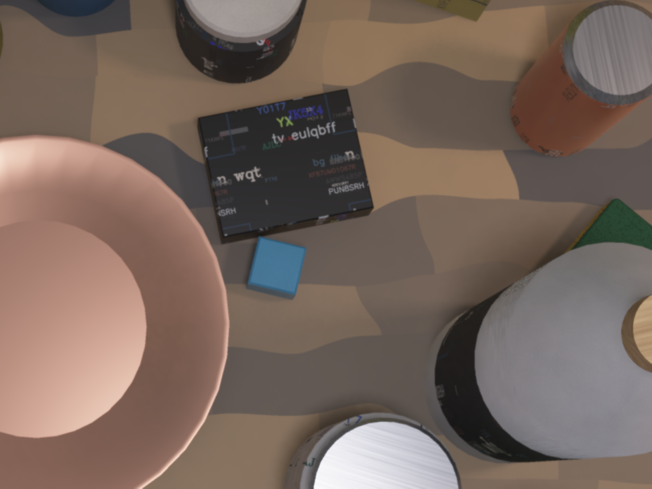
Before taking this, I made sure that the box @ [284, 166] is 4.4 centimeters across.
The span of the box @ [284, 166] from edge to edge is 4.4 centimeters.
